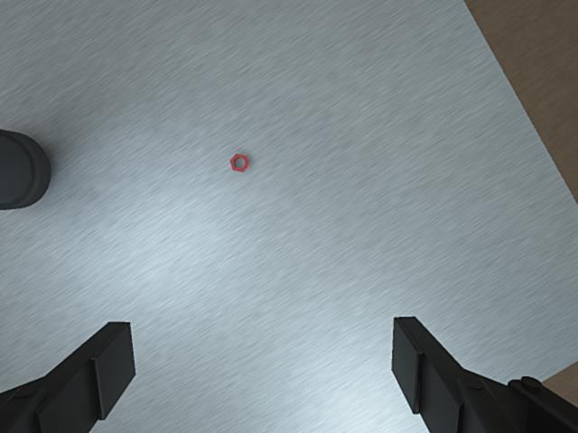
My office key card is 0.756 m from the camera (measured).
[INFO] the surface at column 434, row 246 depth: 0.402 m
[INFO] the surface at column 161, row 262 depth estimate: 0.401 m
